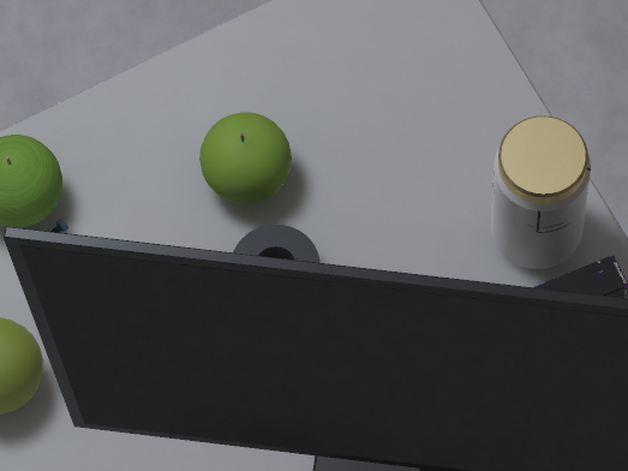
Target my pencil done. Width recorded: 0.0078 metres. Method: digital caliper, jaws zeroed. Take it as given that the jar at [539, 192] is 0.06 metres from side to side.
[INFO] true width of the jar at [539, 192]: 0.06 metres
